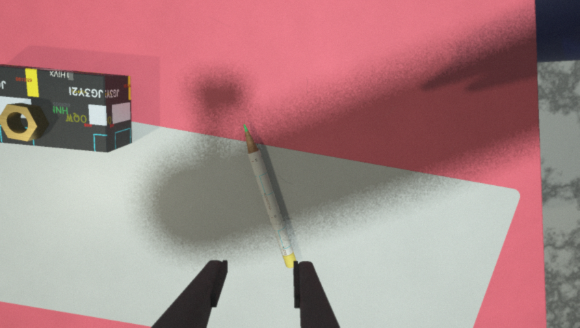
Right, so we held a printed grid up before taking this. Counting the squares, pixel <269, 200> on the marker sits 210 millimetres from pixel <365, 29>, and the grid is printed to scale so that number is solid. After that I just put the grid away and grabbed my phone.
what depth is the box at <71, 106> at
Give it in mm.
331 millimetres.
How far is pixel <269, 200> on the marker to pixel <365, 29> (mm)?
No need to estimate: it's 210 millimetres.
